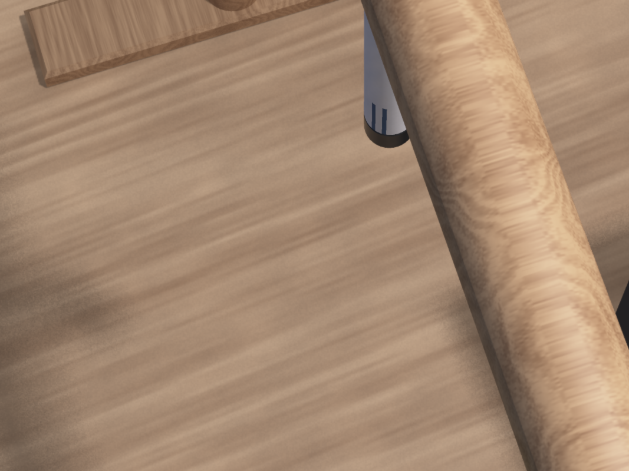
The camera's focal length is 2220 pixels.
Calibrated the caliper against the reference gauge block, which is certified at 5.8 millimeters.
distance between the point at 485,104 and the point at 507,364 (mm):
45
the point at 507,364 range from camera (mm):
372
